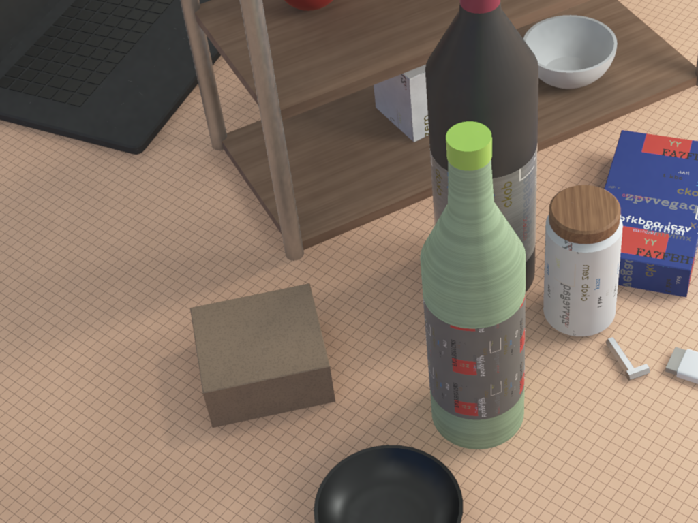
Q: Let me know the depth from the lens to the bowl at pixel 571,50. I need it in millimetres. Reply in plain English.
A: The distance between the lens and the bowl at pixel 571,50 is 1373 millimetres.
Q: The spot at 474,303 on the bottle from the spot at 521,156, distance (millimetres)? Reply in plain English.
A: Measured point to point, the spot at 474,303 on the bottle and the spot at 521,156 are 168 millimetres apart.
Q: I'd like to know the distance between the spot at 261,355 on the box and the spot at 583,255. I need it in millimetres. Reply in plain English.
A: As the crow flies, the spot at 261,355 on the box to the spot at 583,255 is 274 millimetres.
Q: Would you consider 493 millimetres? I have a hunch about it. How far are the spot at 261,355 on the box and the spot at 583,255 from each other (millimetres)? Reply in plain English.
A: Measured point to point, the spot at 261,355 on the box and the spot at 583,255 are 274 millimetres apart.
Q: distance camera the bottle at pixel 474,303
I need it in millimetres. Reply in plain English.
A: The bottle at pixel 474,303 is at a depth of 936 millimetres.
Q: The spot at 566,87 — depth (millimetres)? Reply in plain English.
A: The distance from the camera to the spot at 566,87 is 1325 millimetres.
